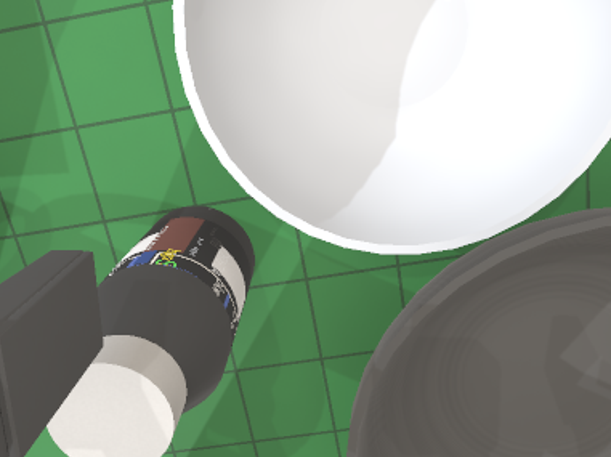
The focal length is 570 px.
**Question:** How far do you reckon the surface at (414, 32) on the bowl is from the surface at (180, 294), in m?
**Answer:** ~0.118 m

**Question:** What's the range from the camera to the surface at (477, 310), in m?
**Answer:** ~0.226 m

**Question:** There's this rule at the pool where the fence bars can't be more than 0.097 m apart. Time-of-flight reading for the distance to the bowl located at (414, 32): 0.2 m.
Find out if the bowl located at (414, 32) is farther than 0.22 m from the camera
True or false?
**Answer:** False

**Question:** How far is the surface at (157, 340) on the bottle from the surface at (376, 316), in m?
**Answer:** ~0.117 m

